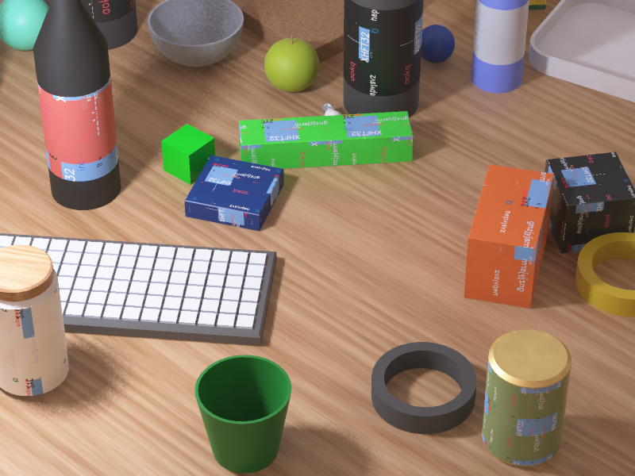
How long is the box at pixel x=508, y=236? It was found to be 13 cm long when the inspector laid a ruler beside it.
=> The true length of the box at pixel x=508, y=236, not its pixel size, is 13 cm.
